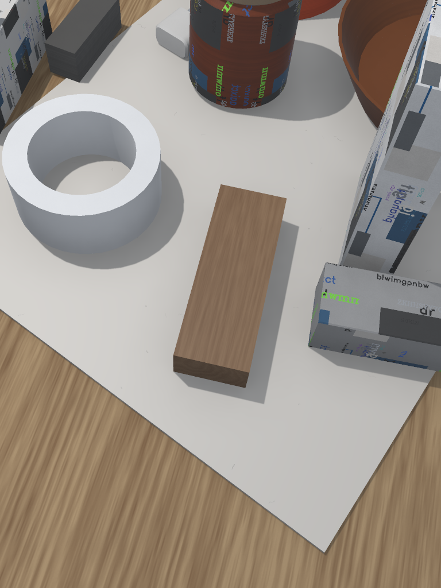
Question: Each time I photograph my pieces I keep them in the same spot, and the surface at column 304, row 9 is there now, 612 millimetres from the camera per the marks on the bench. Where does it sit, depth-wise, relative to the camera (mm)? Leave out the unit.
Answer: 612

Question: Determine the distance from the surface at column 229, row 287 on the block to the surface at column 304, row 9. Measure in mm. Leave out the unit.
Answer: 311

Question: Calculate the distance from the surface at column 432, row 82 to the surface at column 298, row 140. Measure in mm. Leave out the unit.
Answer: 228

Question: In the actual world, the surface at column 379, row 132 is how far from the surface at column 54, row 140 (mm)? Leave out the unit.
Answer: 238

